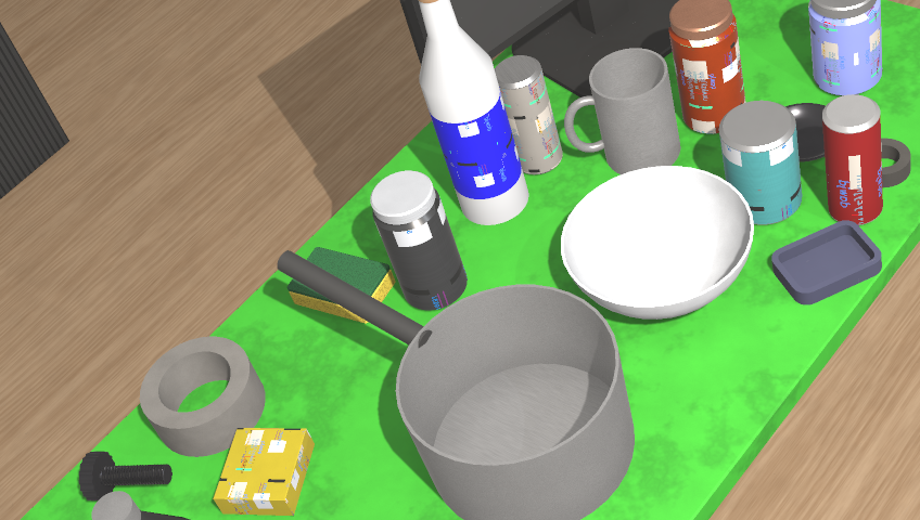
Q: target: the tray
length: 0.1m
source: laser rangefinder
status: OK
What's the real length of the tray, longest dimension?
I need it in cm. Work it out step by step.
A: True size: about 10.0 cm (given)
Answer: 10.0 cm
